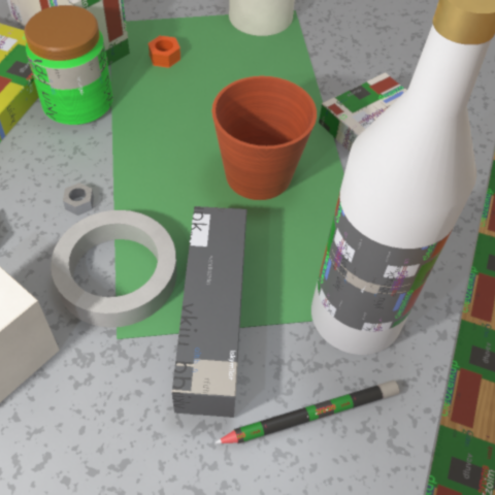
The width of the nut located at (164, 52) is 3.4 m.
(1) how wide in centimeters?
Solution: It looks closer to 3.4 cm, so I'd double-check that 3.4 m.
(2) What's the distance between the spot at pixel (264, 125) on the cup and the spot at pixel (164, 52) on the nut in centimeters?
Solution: 16.9 cm
